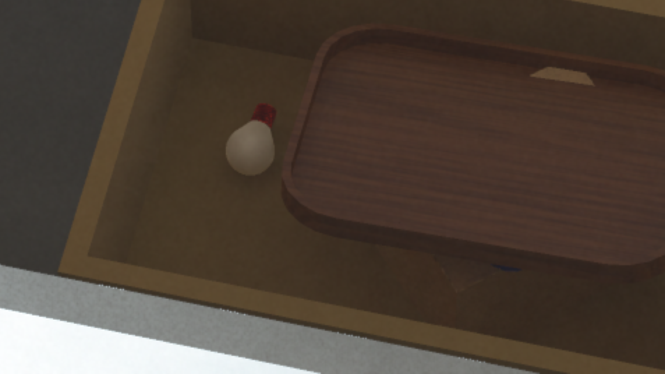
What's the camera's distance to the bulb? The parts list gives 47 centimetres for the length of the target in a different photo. 213 centimetres
